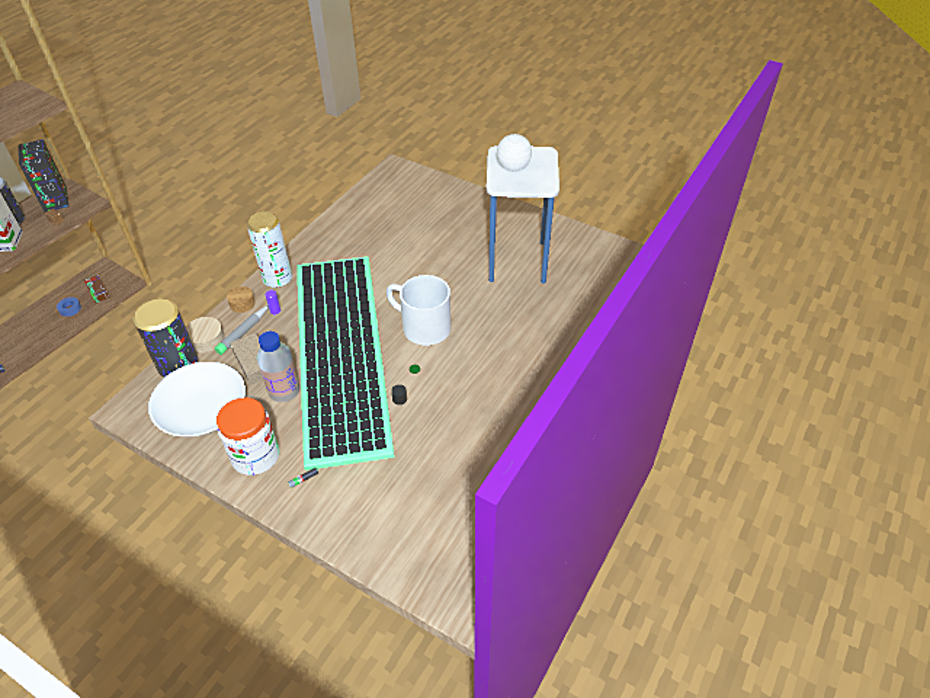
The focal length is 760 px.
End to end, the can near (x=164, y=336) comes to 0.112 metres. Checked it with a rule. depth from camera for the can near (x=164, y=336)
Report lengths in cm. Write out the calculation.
Actual size = 11.2 cm, as given
Endpoints: (149, 301), (179, 367)
Apparent size = √((179 − 149)² + (367 − 301)²) = 72 px
Depth = focal length × actual size / apparent size = 760 × 11.2 / 72 = 118.2 cm
